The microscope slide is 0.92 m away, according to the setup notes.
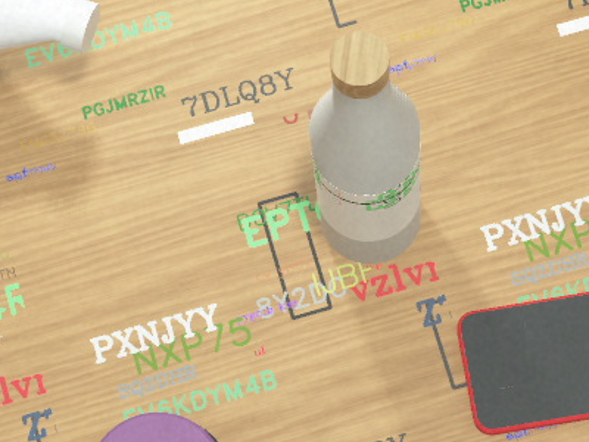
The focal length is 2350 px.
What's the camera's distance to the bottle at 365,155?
It's about 1.24 m away.
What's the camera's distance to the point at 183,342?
It's roughly 1.38 m from the lens.
